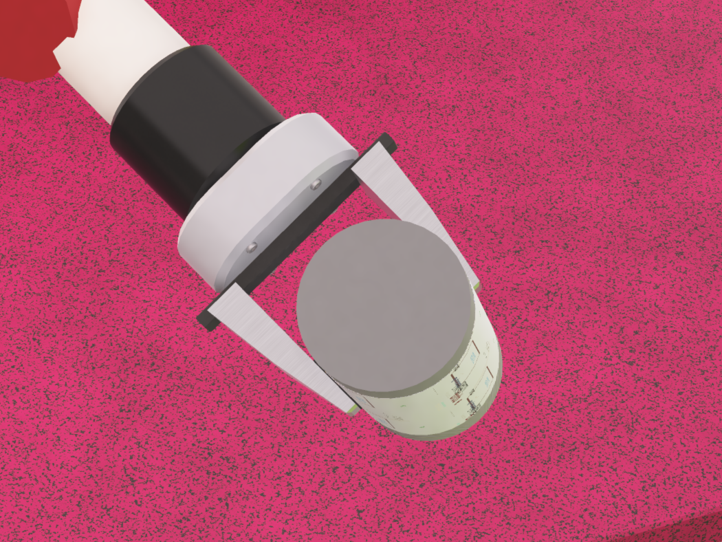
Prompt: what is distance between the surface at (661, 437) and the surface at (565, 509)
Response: 0.087m

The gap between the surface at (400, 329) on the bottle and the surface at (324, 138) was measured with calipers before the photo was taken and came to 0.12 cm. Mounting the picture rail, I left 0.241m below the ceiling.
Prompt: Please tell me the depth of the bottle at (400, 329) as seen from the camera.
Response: 0.706m

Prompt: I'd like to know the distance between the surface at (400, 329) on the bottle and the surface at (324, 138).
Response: Roughly 0.122m. The 0.12 cm figure must have the wrong number or unit.

